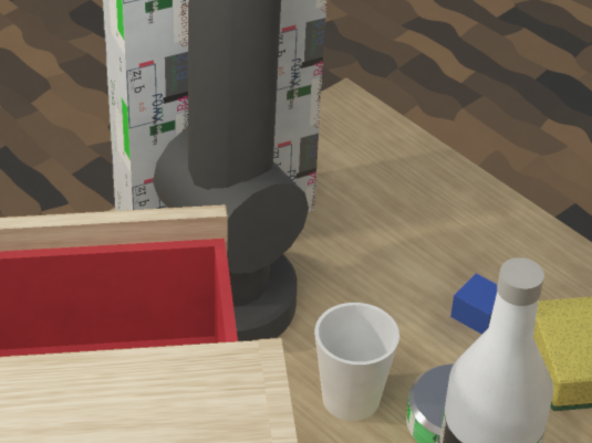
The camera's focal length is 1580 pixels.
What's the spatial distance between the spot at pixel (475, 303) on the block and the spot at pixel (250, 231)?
Approximately 23.6 cm
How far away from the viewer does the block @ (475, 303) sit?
Approximately 143.9 cm
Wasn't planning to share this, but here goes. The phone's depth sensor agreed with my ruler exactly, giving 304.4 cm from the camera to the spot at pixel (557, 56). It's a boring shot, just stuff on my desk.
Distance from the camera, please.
304.4 cm
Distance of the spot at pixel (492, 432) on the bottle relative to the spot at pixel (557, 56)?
Approximately 199 cm
